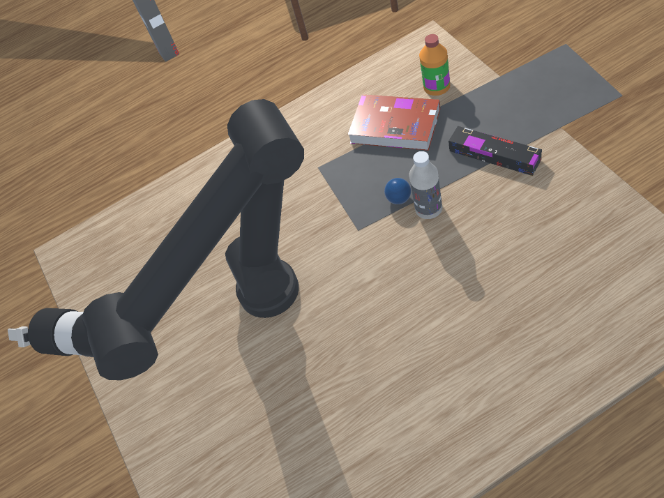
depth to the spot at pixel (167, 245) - 1.22 m
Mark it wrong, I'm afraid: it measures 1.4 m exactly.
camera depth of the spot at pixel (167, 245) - 1.4 m
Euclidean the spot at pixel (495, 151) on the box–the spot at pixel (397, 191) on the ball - 0.26 m
